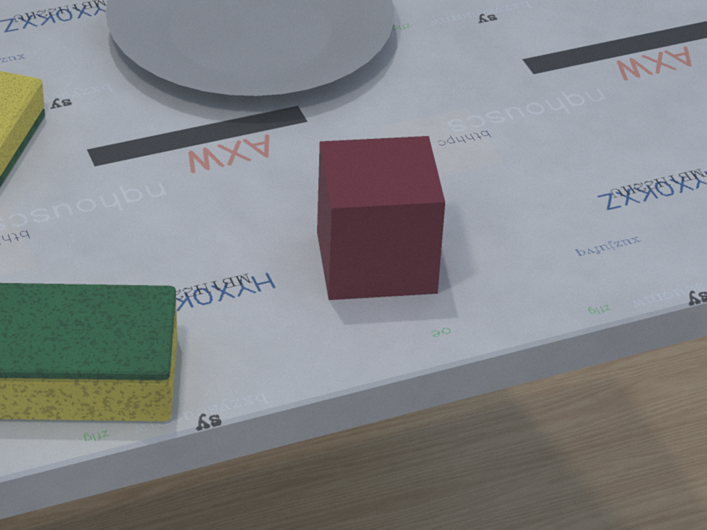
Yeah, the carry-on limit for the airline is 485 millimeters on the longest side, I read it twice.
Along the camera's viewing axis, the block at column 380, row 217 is 1049 millimeters out.
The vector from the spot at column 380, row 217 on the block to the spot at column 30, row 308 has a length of 185 millimeters.
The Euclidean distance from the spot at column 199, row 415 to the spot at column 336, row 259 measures 115 millimeters.
